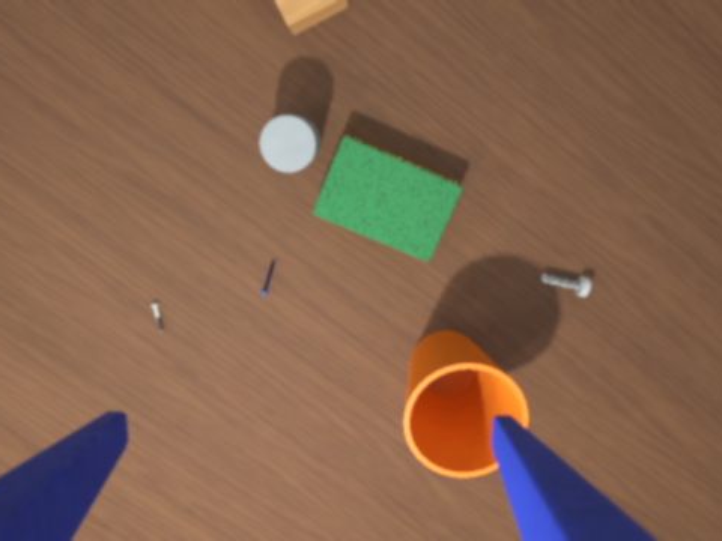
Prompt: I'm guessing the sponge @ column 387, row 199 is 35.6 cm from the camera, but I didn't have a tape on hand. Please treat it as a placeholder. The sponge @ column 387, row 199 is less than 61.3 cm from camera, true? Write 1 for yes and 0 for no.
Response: 1

